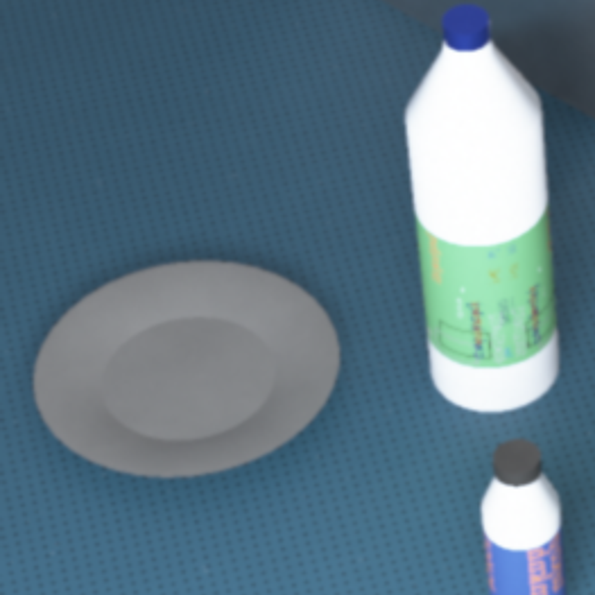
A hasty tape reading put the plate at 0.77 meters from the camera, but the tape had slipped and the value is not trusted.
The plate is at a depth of 2.89 meters.
